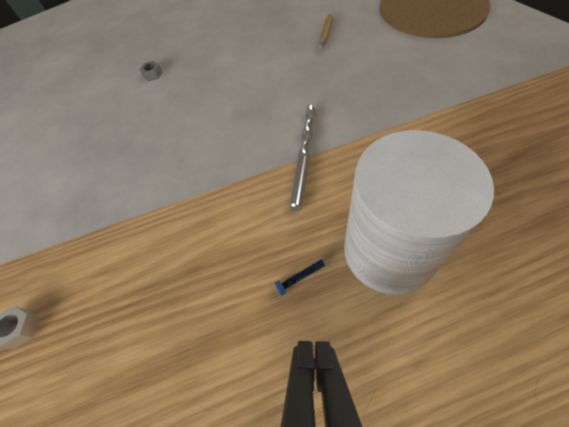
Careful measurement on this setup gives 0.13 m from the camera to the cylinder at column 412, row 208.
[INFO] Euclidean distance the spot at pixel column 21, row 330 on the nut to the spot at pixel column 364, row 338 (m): 0.193
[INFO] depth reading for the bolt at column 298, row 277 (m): 0.191
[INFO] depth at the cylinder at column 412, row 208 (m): 0.13
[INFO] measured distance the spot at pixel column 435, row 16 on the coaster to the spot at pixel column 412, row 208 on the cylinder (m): 0.275
